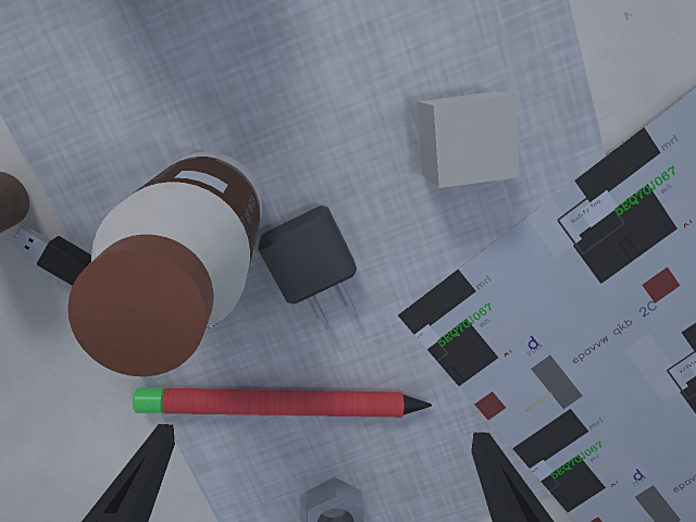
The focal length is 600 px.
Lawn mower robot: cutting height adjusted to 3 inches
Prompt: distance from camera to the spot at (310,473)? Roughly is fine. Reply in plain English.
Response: 11 inches or so.

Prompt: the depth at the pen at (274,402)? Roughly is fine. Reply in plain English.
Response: It's 10 inches away.

